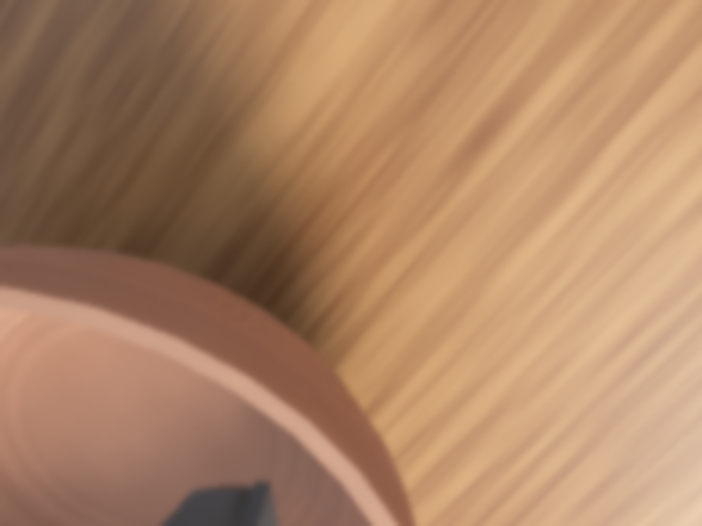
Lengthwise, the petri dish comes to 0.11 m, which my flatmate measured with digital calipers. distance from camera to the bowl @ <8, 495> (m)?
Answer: 0.21
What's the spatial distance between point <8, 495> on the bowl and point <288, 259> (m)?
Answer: 0.08
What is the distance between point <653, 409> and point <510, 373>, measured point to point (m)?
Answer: 0.03
